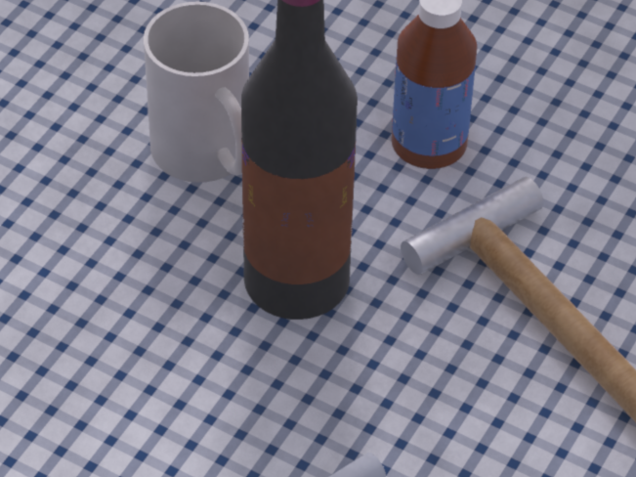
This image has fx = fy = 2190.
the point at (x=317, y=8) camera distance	1.3 m
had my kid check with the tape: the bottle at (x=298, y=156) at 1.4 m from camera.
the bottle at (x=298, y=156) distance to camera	1.4 m
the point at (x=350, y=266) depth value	1.5 m
